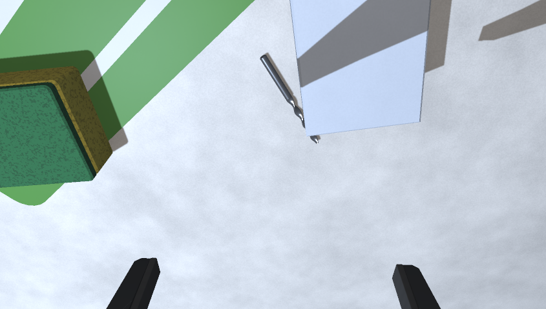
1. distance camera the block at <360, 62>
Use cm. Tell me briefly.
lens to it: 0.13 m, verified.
Using the given value, 13 cm.
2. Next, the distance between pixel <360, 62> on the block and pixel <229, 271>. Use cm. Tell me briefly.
It comes to 19.2 cm.
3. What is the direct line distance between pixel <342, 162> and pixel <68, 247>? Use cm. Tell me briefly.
I get 20.4 cm.
